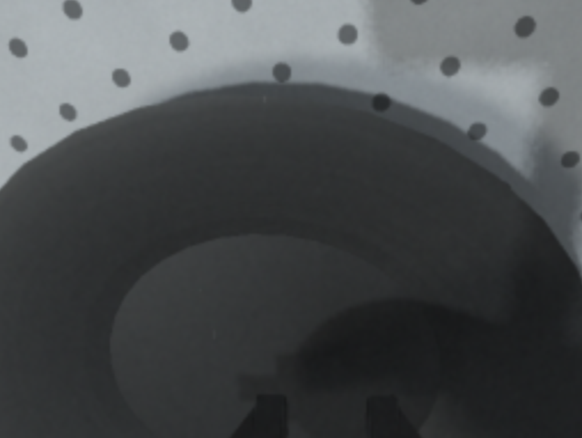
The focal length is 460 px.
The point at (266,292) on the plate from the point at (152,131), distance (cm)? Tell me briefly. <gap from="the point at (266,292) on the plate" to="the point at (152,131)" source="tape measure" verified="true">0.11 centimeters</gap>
About 5.6 centimeters, going by the photo. Is 0.11 centimeters a typo?

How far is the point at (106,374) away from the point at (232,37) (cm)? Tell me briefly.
Roughly 11.4 centimeters in a straight line.

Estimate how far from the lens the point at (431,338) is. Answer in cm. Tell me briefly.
It's about 13.4 centimeters away.

